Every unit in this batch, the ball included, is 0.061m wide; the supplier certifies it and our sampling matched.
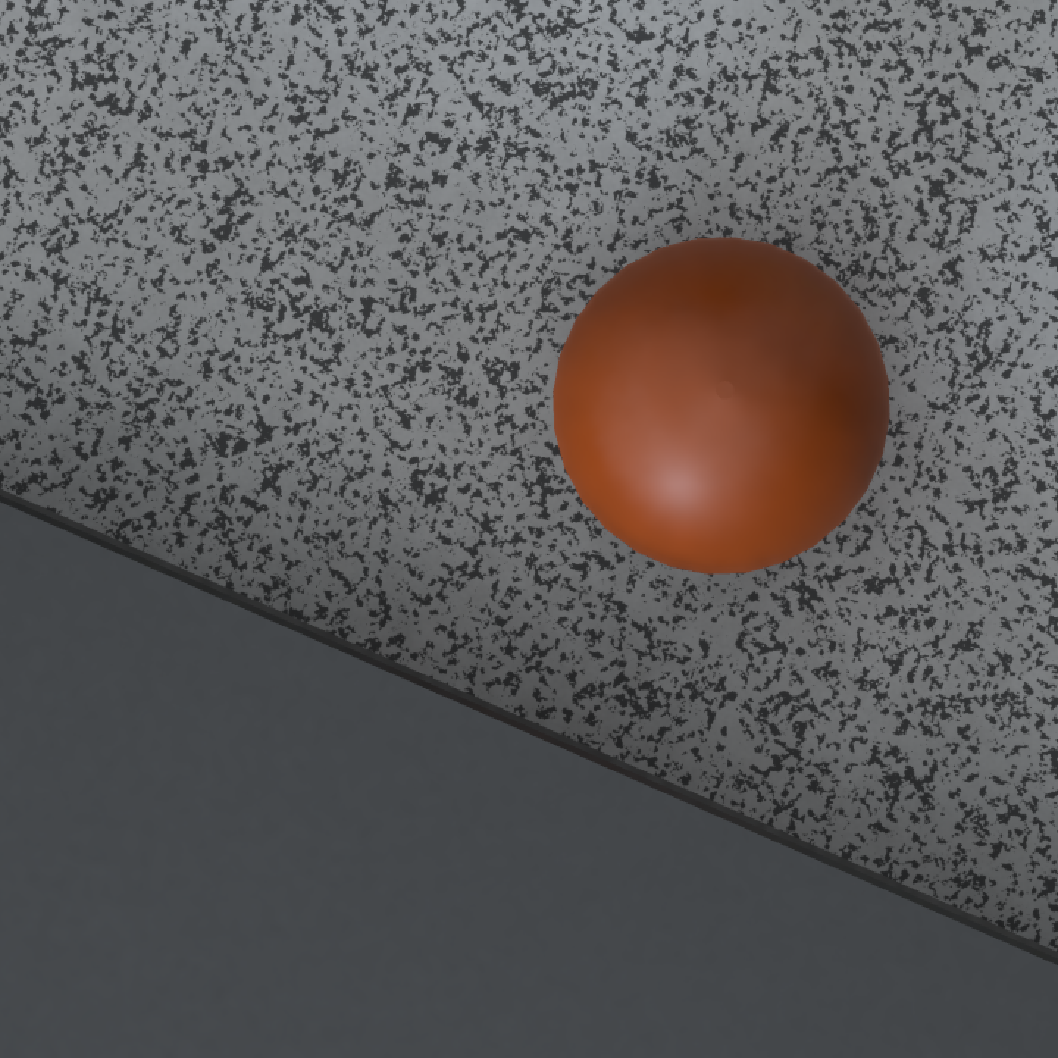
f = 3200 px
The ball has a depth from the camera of 0.564m.
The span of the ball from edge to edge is 0.061m.
